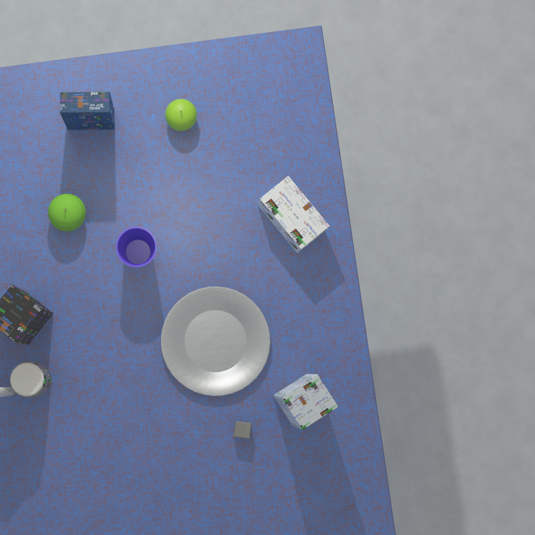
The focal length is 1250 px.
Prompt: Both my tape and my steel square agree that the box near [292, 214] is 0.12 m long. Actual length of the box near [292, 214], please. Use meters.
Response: 0.12 m.

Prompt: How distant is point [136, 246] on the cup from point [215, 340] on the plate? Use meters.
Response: About 0.23 m.

